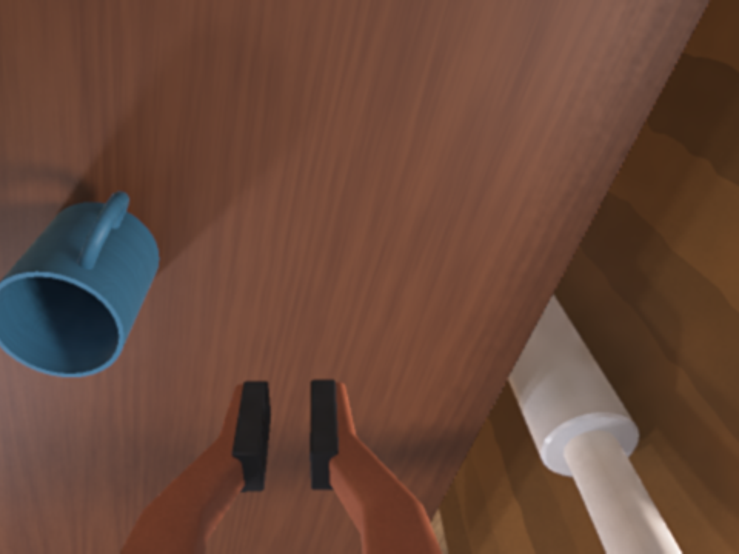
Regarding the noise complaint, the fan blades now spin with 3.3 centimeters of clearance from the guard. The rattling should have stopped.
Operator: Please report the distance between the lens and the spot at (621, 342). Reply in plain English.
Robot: The spot at (621, 342) sits about 62.3 centimeters away.
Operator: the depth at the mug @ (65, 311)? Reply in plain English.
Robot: Looks like 38.8 centimeters.
